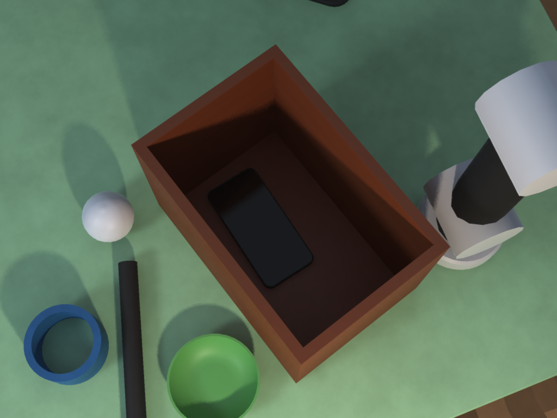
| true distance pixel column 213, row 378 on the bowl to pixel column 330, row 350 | 7 inches |
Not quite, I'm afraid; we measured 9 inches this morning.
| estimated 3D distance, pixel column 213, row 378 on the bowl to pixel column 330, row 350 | 9 inches |
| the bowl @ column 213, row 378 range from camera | 53 inches |
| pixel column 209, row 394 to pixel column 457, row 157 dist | 24 inches |
